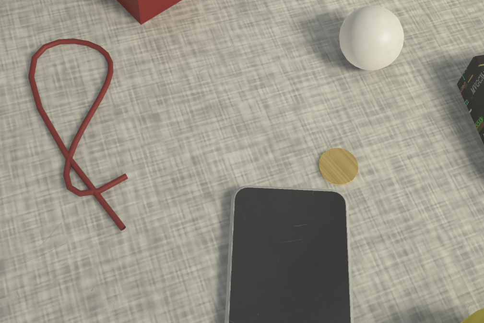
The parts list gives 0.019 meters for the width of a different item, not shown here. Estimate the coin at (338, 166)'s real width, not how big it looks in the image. around 0.025 meters
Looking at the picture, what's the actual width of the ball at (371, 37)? around 0.042 meters
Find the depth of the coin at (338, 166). around 0.41 meters
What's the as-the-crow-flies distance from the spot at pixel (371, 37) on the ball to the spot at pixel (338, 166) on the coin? around 0.084 meters
